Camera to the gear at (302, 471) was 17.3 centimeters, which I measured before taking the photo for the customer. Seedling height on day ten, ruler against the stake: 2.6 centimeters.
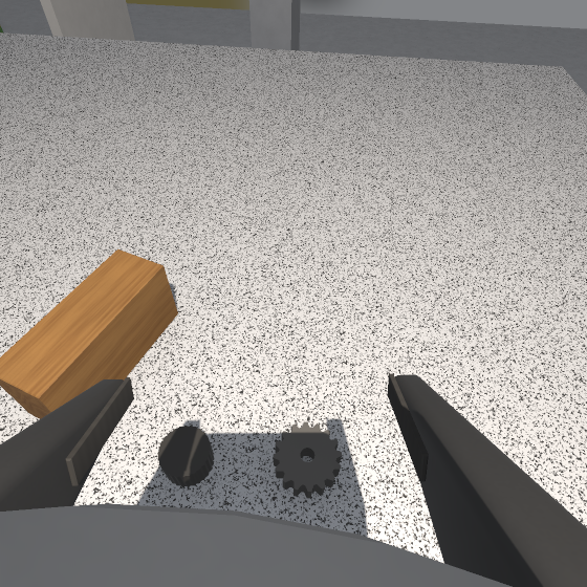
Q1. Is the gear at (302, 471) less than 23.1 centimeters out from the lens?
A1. yes

